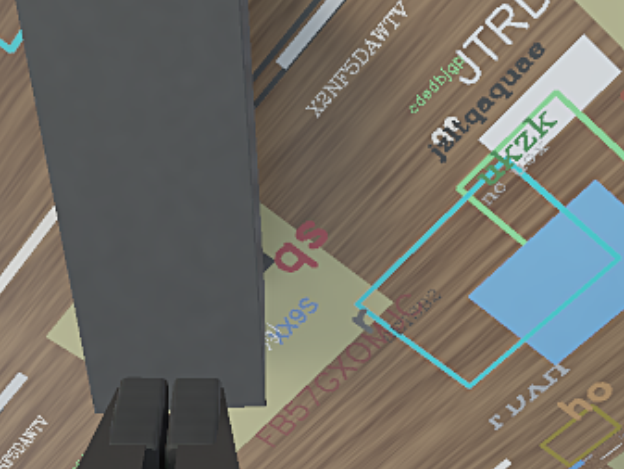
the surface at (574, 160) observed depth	27.2 centimeters.
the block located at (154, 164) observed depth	18.7 centimeters.
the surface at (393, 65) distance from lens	25.2 centimeters.
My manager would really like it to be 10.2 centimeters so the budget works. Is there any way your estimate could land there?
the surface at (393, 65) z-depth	25.2 centimeters.
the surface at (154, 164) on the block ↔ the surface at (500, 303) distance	16.6 centimeters.
